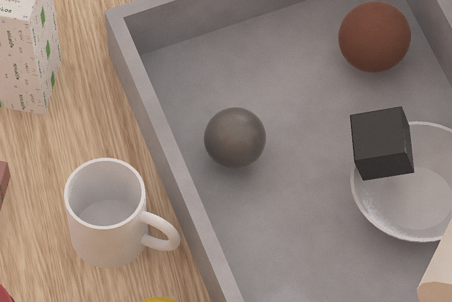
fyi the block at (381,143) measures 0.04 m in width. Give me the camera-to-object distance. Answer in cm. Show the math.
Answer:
Actual span ~ 4.0 cm (given)
Opposite edges: (352, 148), (410, 139)
Span in the image = sqrt((410 - 352)**2 + (148 - 139)**2) = 59 px
Focal length ~ 1790 px
Depth = focal length * actual span / span in the image = 1790 * 4.0 / 59 = 121.4 cm
